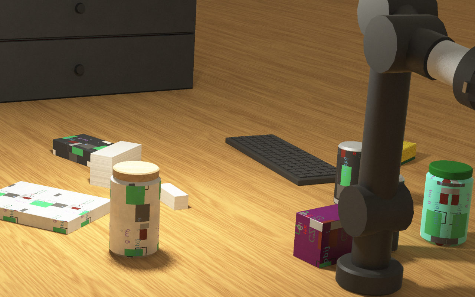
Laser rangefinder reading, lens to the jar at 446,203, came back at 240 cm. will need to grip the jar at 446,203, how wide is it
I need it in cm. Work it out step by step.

Depth = 240.0 cm, as given
Edge pixels: (423, 200), (470, 206)
Size in pixels = sqrt((470 - 423)^2 + (206 - 200)^2) = 47 px
Focal length: about 980 px
Actual size = depth * size in pixels / focal length = 240.0 * 47 / 980 = 11.5 cm
